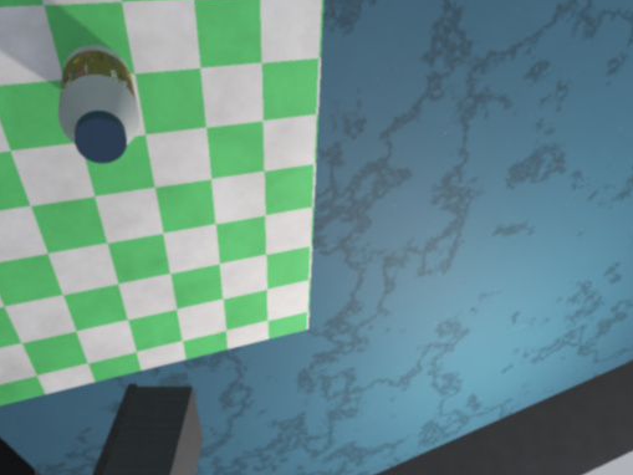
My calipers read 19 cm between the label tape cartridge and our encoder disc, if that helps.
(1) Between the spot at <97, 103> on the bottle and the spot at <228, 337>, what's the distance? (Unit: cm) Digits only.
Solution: 37.8
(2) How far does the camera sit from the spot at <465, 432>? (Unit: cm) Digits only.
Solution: 103.5
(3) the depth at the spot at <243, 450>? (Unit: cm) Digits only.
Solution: 77.5
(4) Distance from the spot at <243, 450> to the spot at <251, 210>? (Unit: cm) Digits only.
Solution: 45.6
